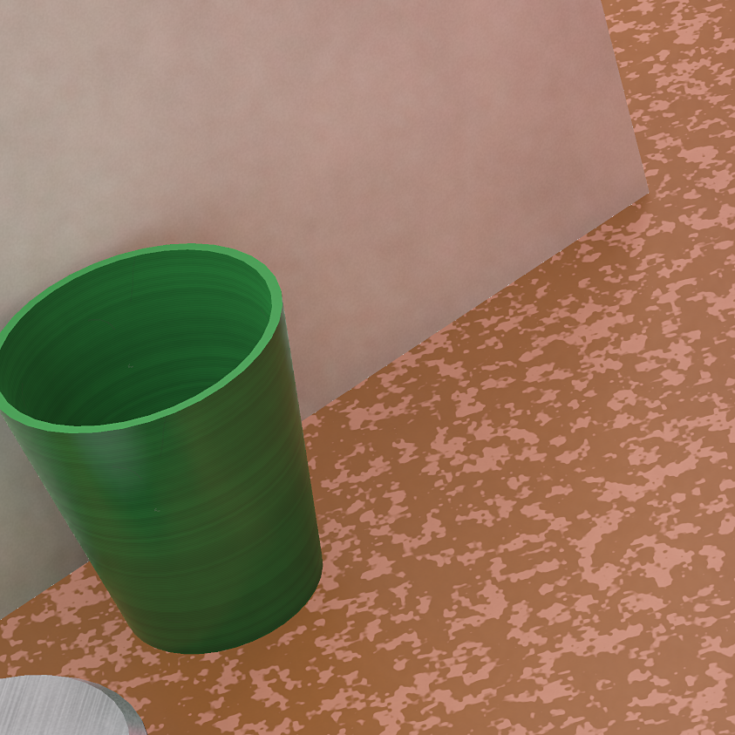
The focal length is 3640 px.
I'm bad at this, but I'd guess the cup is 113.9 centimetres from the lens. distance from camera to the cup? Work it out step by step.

Actual size ~ 7.5 cm
Edge pixels: (64, 517), (294, 378)
Size in the image = sqrt((294 - 64)**2 + (517 - 378)**2) = 269 px
Distance = focal length * actual size / size in the image = 3640 * 7.5 / 269 = 101.5 cm
